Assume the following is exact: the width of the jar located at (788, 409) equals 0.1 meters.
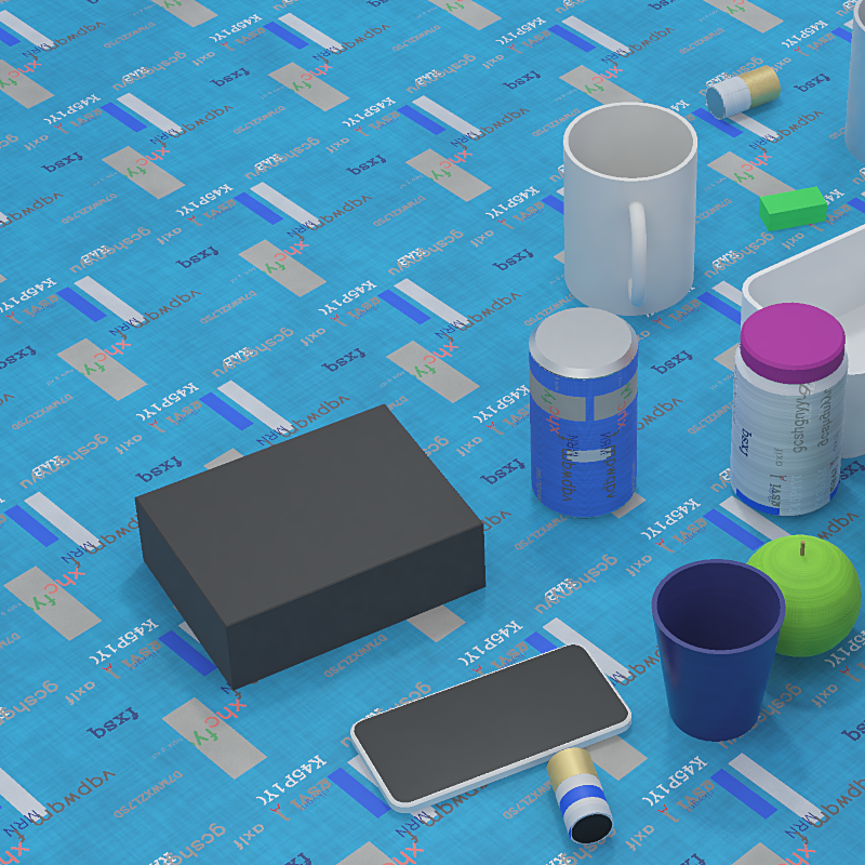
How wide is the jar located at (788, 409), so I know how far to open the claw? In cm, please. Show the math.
Physical size = 10.0 cm (as stated)
So the width is 10.0 cm.
